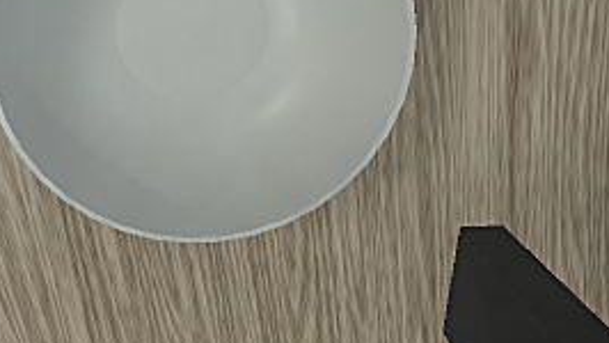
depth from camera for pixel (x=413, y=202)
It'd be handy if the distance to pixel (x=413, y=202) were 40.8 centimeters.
39.7 centimeters
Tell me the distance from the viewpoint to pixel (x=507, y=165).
39.7 centimeters
